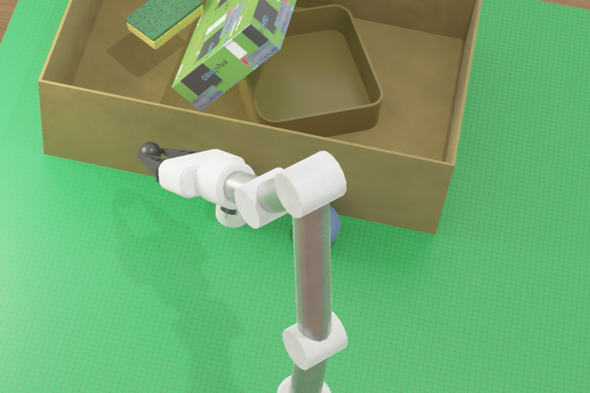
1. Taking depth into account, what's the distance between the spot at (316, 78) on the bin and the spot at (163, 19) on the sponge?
roughly 0.9 feet
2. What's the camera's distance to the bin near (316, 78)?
The depth is 8 feet.
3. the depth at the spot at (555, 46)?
8.2 feet or so.
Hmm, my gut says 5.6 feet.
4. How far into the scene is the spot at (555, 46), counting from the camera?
That's 8.2 feet.
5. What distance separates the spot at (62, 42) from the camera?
Maybe 7.4 feet.
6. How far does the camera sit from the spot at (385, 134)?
Depth: 7.8 feet.
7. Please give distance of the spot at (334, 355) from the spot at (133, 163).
1.4 feet or so.
